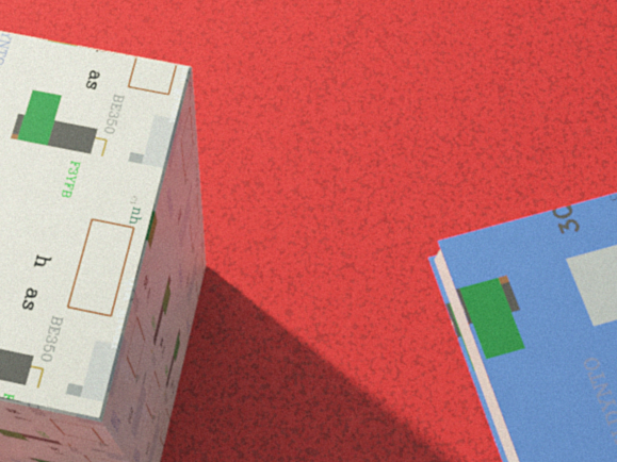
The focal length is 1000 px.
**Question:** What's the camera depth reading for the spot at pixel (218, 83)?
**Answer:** The spot at pixel (218, 83) sits 0.444 m from the camera.

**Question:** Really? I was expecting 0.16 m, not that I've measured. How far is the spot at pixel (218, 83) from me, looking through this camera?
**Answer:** The range from the camera to the spot at pixel (218, 83) is 0.444 m.

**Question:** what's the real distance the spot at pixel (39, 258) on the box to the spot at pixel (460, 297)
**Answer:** The distance from the spot at pixel (39, 258) on the box to the spot at pixel (460, 297) is 0.198 m.

